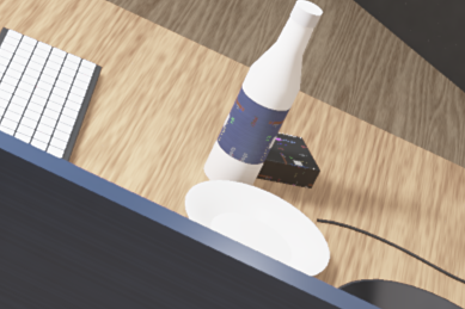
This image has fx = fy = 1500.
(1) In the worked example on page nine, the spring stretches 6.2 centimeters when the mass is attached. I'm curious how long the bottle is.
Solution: ~23 centimeters
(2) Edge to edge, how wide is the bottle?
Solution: ~6 centimeters
